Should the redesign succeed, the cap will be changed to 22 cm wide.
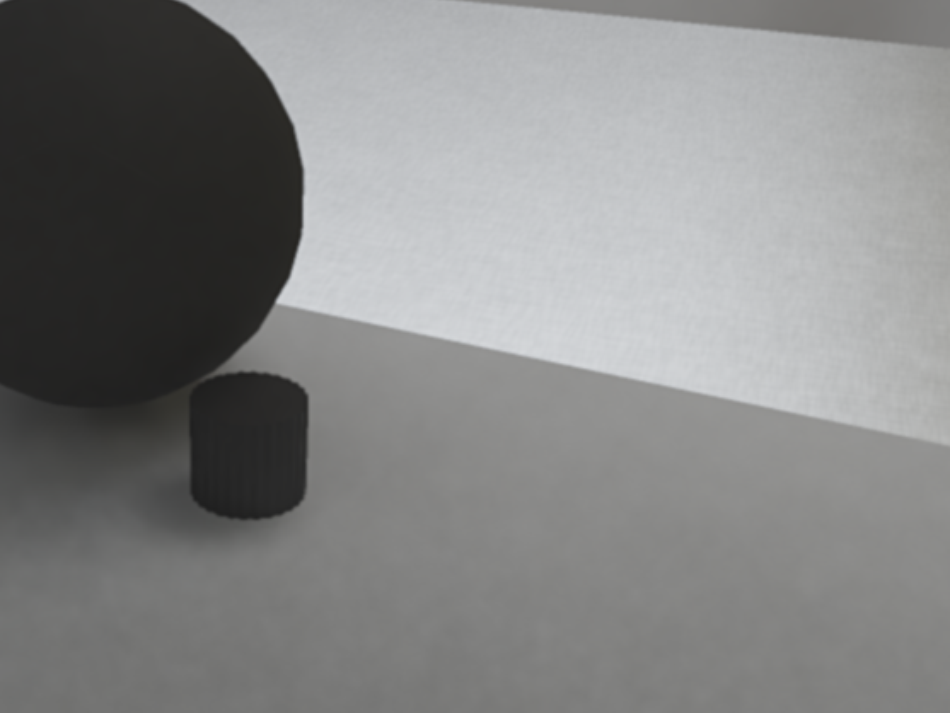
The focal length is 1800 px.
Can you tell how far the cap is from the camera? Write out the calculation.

Real size: about 1.7 cm
Endpoints: (190, 446), (306, 446)
Size in the image = 306 - 190 = 116 px
Distance = focal length * real size / size in the image = 1800 * 1.7 / 116 = 26.4 cm
